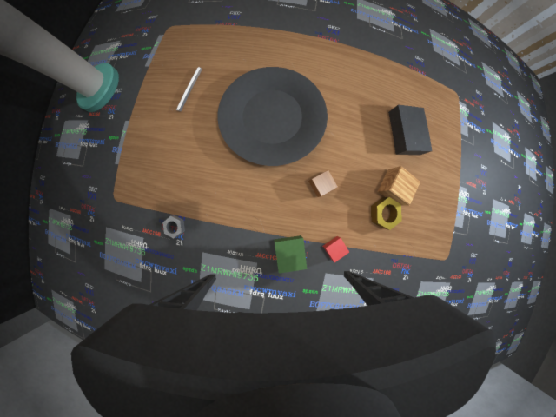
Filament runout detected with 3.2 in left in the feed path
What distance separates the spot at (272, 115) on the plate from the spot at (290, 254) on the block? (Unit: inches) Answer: 7.1 in.
